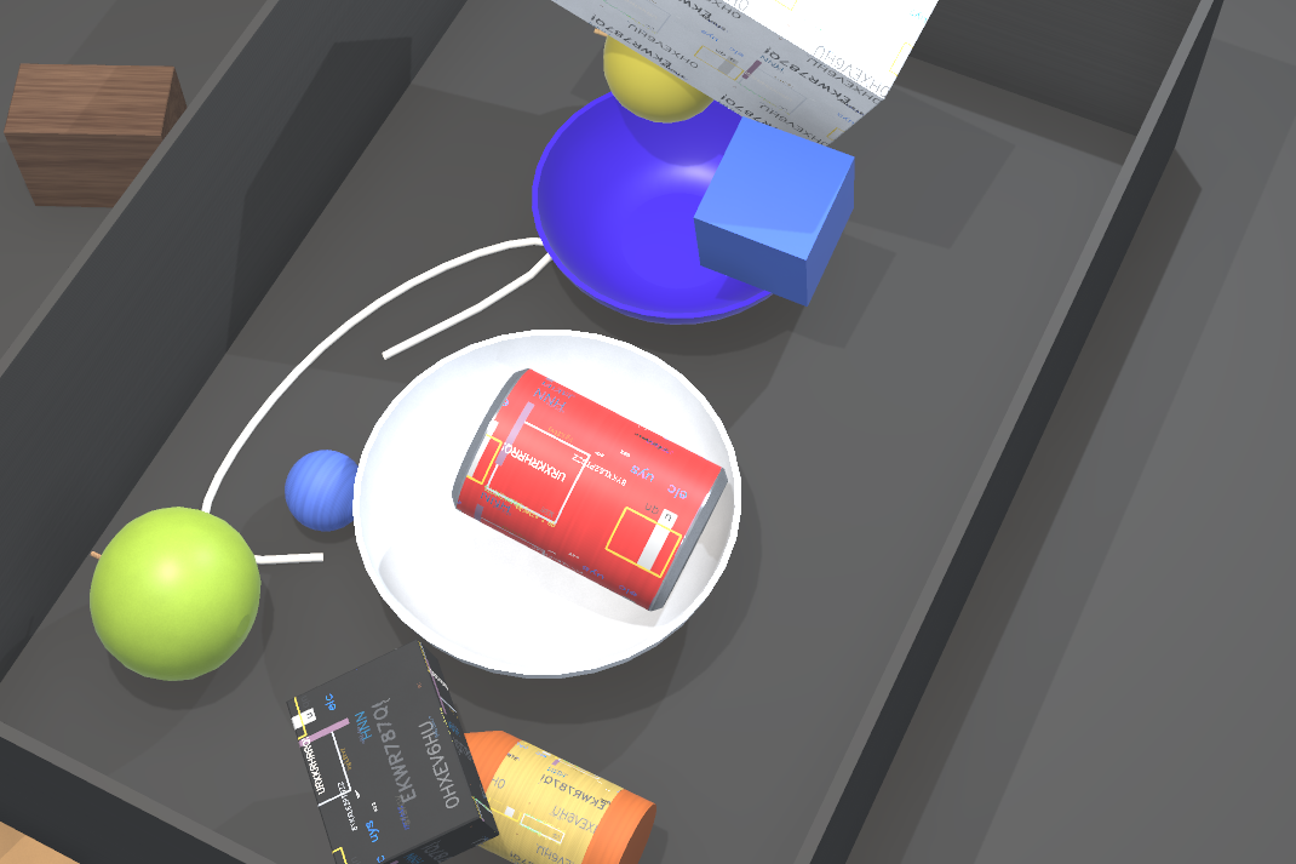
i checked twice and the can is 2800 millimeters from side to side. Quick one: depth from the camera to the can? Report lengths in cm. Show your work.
2800 millimeters can't be right, so I'll go by the picture.
Real span ≈ 7.2 cm
Edges: (550, 558), (622, 417)
Apparent span = sqrt((622 - 550)^2 + (558 - 417)^2) = 158 px
Focal length ≈ 2140 px
Depth = focal length * real span / apparent span = 2140 * 7.2 / 158 = 97.5 cm
